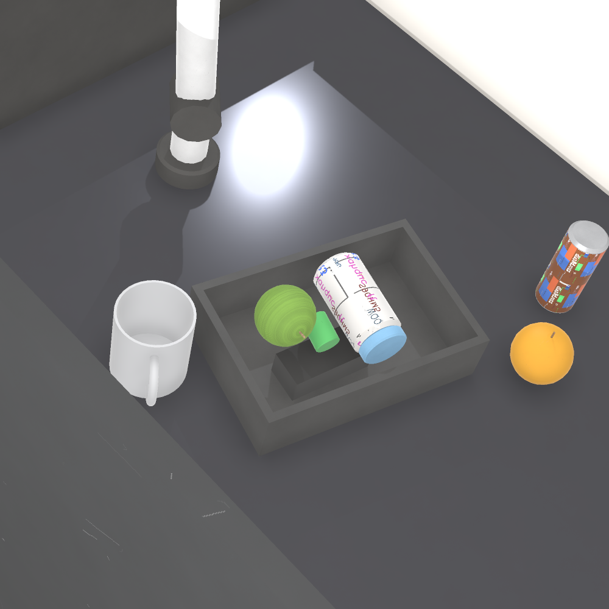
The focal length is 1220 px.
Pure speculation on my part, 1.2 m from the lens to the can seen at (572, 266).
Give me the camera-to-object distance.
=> 1.51 m.
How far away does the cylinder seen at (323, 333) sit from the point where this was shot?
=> 1.42 m.
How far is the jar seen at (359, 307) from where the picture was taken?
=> 1.42 m.
